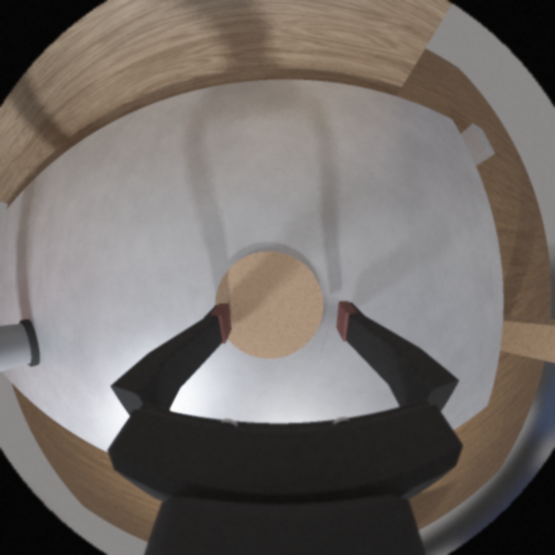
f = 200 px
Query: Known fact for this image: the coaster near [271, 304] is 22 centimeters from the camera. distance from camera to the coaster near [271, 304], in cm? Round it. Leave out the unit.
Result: 22
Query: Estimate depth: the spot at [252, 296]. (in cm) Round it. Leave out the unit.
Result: 22
